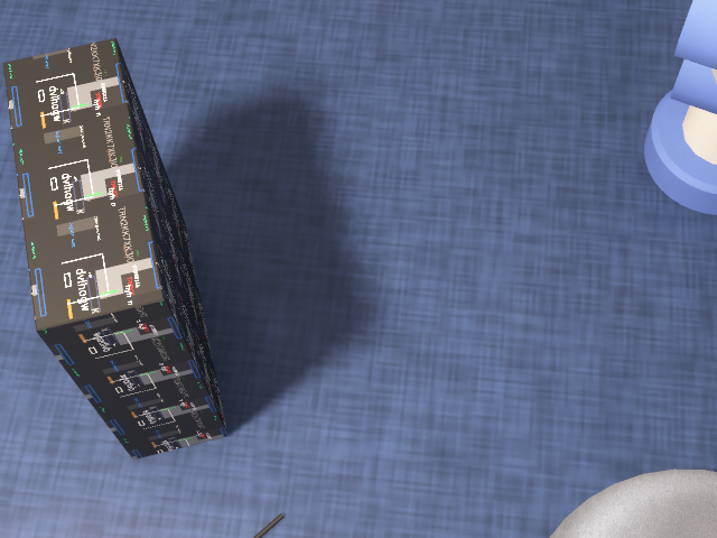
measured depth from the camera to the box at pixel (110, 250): 55 centimeters
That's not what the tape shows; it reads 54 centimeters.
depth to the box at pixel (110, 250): 54 centimeters
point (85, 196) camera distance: 55 centimeters
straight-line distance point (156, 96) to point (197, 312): 21 centimeters
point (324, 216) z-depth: 78 centimeters
